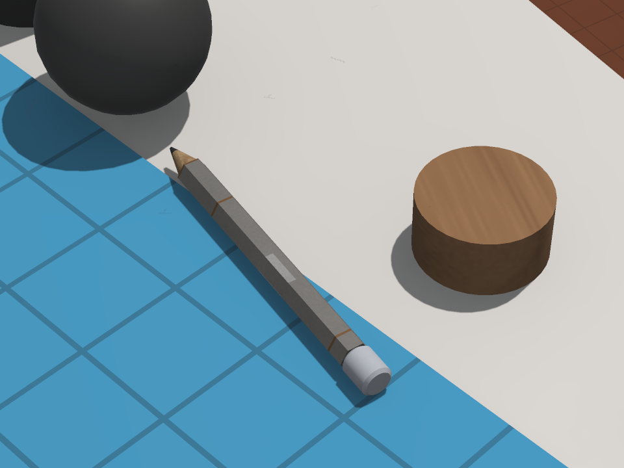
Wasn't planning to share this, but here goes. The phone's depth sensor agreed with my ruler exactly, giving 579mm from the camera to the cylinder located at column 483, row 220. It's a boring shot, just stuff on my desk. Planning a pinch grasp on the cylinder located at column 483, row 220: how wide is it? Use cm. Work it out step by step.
Distance from the camera: about 57.9 cm (as stated)
Opposite edges: (412, 217), (553, 223)
Span in the image = sqrt((553 - 412)^2 + (223 - 217)^2) = 141 px
Focal length: about 1690 px
Physical span = distance from the camera * span in the image / focal length = 57.9 * 141 / 1690 = 4.8 cm
